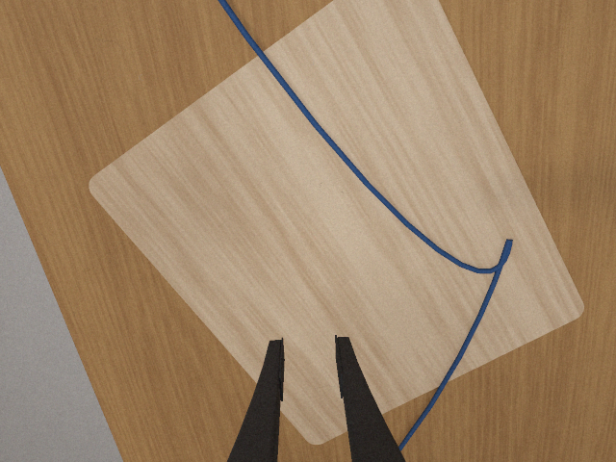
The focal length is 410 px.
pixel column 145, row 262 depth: 12 in.
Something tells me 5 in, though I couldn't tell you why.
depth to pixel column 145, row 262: 12 in.
